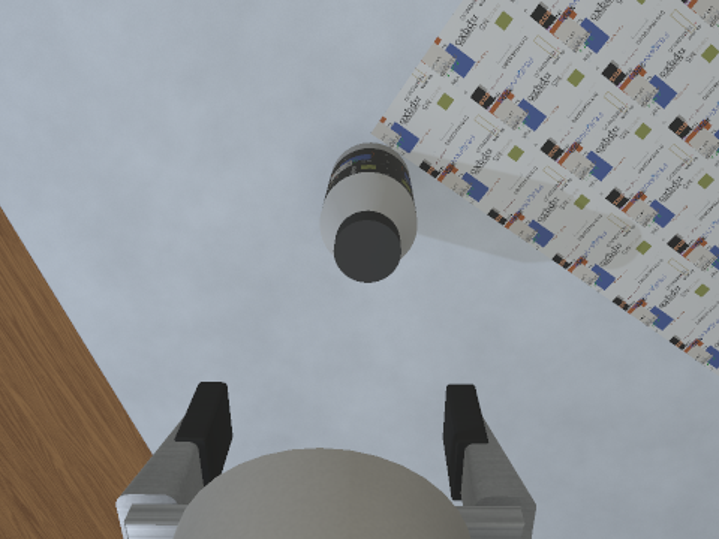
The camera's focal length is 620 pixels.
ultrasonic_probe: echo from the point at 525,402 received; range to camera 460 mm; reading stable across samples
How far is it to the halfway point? Going by the figure you gave, it's 230 mm.
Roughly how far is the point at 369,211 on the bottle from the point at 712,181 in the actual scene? 241 mm
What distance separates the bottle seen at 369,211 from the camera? The depth is 292 mm.
